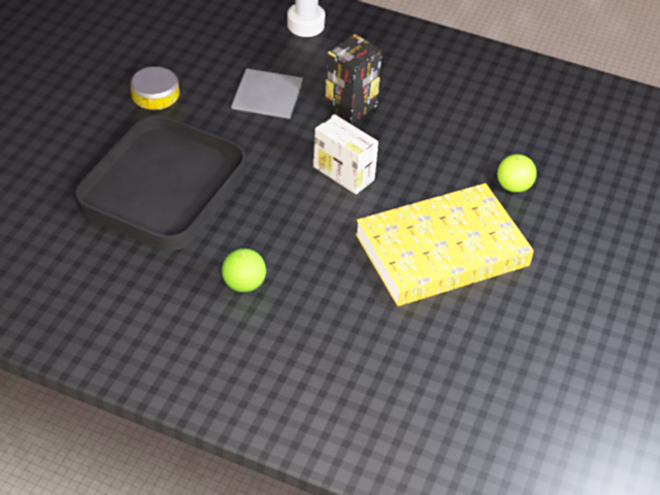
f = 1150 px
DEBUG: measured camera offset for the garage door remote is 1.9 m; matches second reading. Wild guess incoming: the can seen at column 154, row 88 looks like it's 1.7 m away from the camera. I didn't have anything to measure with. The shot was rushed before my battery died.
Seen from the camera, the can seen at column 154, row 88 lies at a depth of 2 m.
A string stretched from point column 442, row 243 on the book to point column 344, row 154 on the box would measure 0.2 m.
